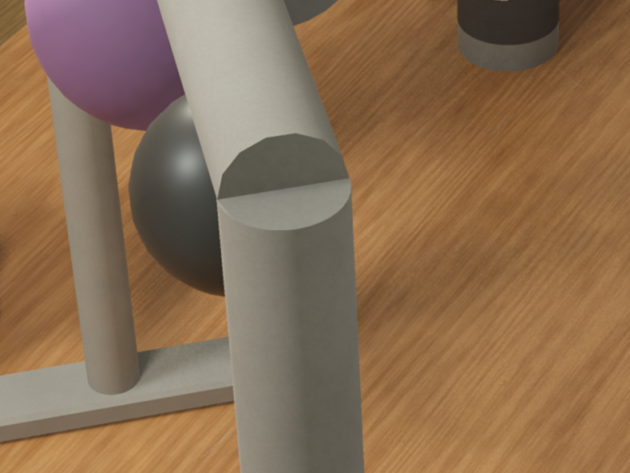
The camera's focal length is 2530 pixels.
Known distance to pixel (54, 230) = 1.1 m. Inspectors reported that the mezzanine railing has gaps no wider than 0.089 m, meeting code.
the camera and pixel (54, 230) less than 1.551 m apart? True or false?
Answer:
true
